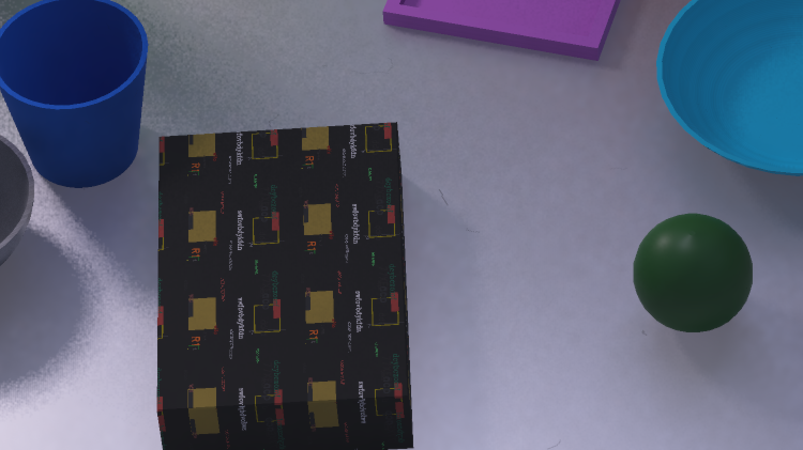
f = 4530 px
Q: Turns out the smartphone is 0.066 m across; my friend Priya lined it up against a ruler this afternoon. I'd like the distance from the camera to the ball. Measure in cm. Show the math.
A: True size ≈ 6.2 cm
Edge pixels: (633, 273), (752, 273)
Size in the image = 752 - 633 = 119 px
Depth = focal length × true size / size in the image = 4530 × 6.2 / 119 = 236.0 cm
